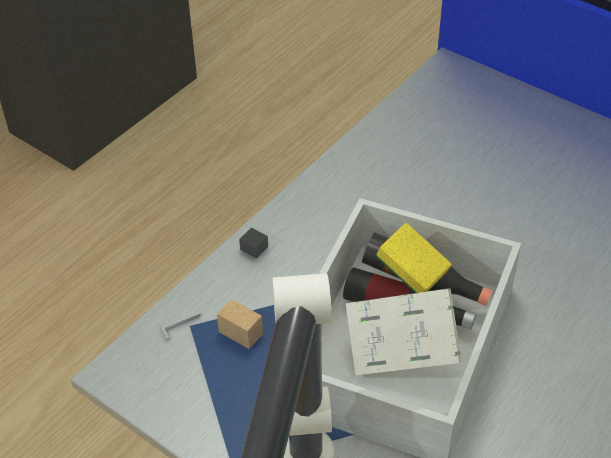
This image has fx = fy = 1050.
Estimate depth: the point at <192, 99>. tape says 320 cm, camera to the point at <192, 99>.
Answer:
320 cm
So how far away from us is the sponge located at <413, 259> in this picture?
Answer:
177 cm
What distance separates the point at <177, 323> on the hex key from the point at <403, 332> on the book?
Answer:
40 cm
